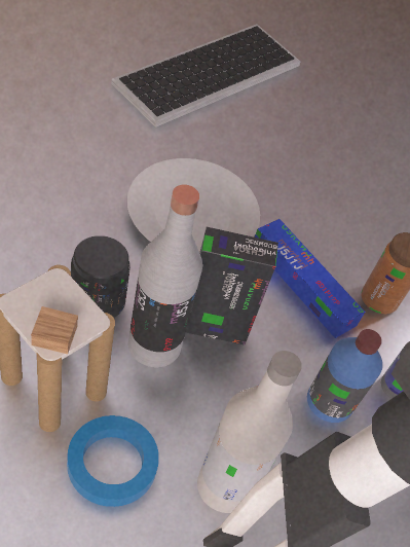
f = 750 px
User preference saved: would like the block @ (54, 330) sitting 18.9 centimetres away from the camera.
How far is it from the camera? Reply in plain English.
About 82.5 centimetres from the camera.
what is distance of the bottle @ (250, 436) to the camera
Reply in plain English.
77.3 centimetres.
